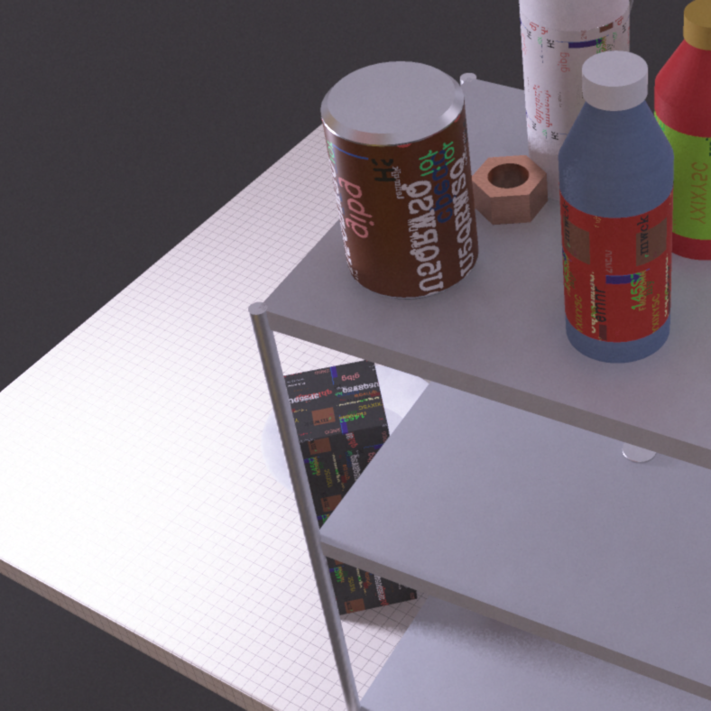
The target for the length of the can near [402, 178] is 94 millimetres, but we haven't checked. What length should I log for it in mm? It measures roughly 126 millimetres.
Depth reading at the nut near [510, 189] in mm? It's roughly 832 millimetres from the lens.
